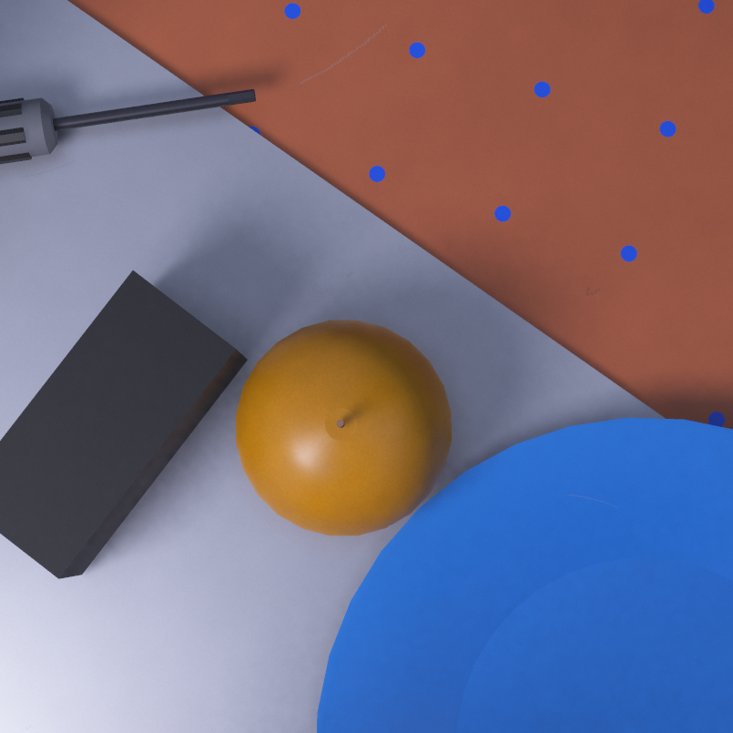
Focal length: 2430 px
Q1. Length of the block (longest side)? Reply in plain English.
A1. around 10 centimeters

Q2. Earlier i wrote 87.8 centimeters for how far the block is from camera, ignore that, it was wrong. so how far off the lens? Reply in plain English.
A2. Roughly 84.9 centimeters.

